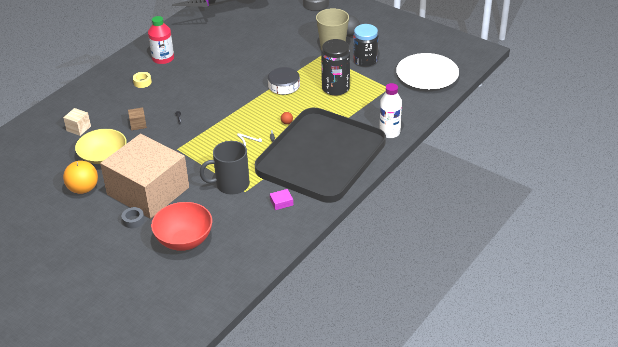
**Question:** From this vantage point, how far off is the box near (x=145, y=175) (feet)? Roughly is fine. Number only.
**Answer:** 7

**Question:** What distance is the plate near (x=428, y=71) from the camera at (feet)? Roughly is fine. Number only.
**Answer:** 8

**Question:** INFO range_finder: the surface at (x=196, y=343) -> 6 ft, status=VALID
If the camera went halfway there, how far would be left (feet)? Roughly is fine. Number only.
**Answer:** 3

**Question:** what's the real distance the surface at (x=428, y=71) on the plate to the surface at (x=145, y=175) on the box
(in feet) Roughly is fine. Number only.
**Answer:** 3

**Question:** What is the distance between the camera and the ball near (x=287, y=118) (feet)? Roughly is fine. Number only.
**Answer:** 8

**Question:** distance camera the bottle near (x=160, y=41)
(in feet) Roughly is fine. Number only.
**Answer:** 8

